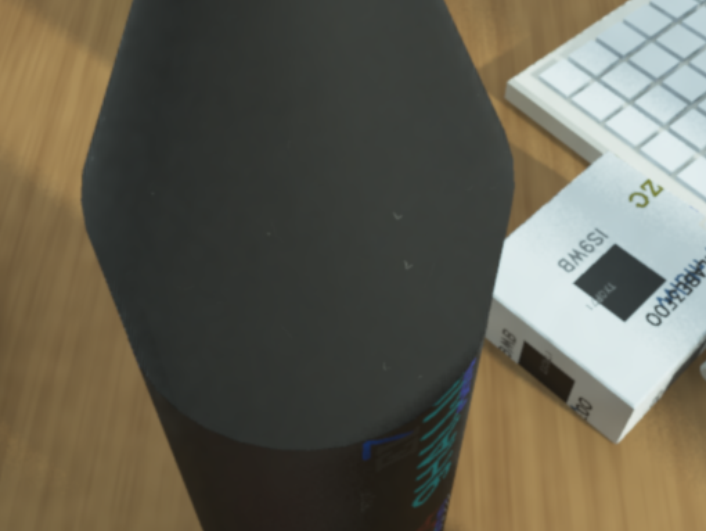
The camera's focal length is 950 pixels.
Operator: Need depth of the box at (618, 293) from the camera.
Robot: Approximately 338 millimeters.
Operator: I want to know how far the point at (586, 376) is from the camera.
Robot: Approximately 324 millimeters.
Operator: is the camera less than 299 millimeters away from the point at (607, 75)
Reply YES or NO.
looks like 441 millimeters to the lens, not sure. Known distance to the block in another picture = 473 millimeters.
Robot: NO.
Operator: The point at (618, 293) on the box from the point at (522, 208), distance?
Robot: Approximately 72 millimeters.
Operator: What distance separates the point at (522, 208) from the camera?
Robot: Approximately 397 millimeters.
